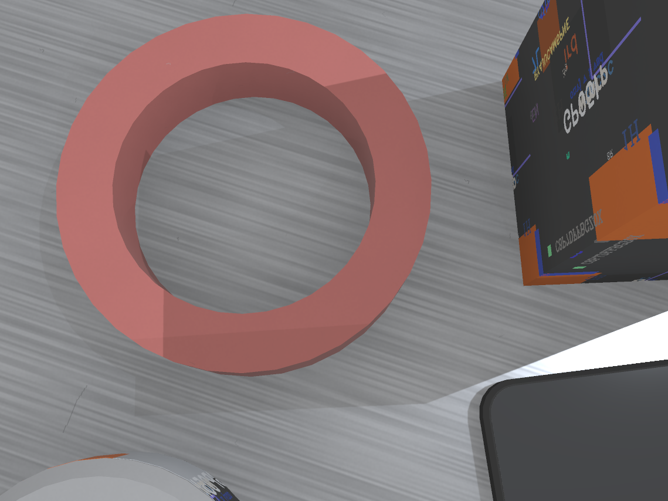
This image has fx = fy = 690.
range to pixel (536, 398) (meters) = 0.202
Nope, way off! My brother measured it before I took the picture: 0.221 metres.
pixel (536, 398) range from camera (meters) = 0.221
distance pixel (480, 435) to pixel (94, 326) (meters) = 0.134
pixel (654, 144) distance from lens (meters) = 0.141
